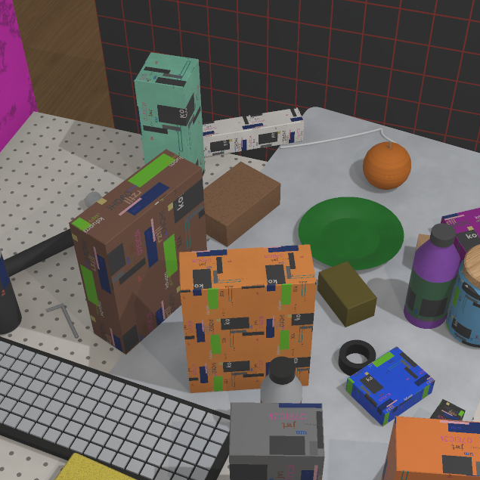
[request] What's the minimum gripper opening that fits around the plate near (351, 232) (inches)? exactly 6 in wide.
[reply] 6
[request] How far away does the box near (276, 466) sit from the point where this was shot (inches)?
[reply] 34
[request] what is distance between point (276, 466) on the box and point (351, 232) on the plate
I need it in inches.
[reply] 20
